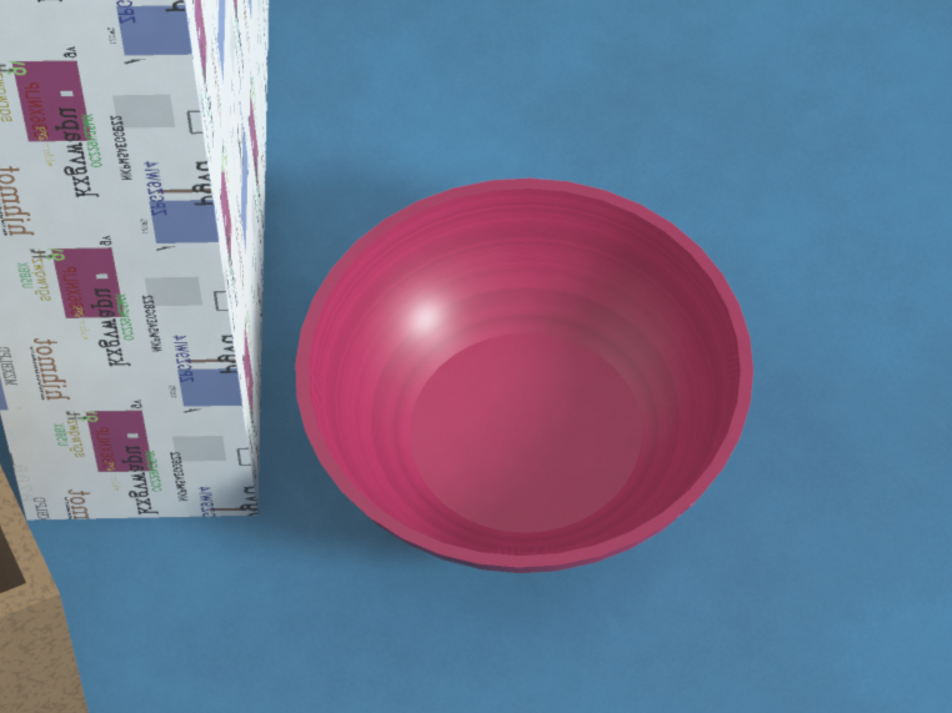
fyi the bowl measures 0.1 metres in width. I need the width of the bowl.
0.1 metres.
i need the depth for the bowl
0.881 metres.
